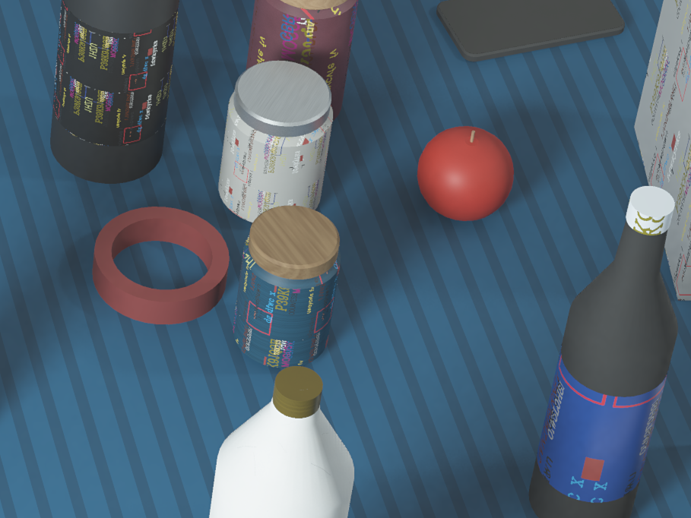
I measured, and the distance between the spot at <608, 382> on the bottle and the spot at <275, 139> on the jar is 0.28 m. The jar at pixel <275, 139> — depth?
2.07 m
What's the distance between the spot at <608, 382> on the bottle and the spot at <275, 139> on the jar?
0.28 m
